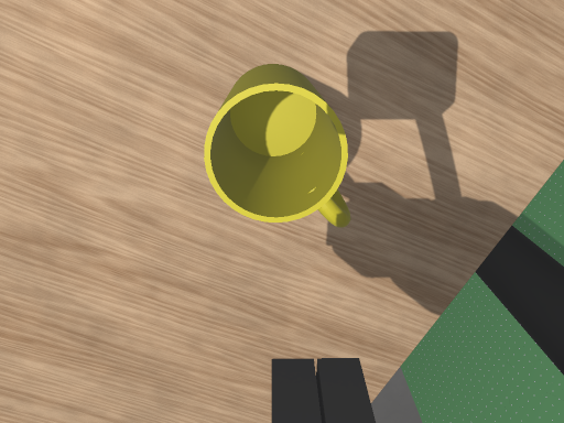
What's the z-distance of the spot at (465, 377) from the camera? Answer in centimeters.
Somewhere near 70 centimeters.
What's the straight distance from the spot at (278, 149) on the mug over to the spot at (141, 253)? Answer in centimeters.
roughly 14.6 centimeters
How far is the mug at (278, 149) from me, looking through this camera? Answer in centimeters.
Approximately 28.8 centimeters.
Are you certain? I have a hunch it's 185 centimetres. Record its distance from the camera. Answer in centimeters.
28.8 centimeters.
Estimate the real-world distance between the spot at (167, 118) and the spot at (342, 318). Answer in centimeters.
They're about 23.1 centimeters apart.
